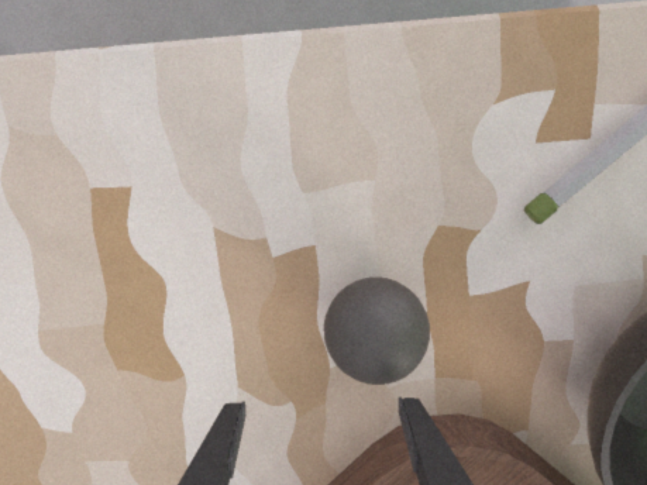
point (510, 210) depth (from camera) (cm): 19.4
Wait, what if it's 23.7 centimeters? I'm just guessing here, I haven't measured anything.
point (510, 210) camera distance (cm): 19.4
